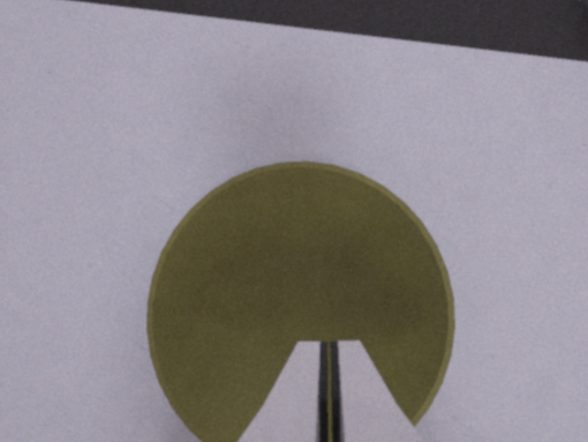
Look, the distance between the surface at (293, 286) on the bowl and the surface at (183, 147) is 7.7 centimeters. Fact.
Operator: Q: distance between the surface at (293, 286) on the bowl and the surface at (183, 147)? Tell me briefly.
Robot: I get 7.7 centimeters.
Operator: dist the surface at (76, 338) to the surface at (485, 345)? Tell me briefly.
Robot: Straight line: 16.8 centimeters.
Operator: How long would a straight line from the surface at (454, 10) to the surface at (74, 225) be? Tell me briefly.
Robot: I get 18.8 centimeters.
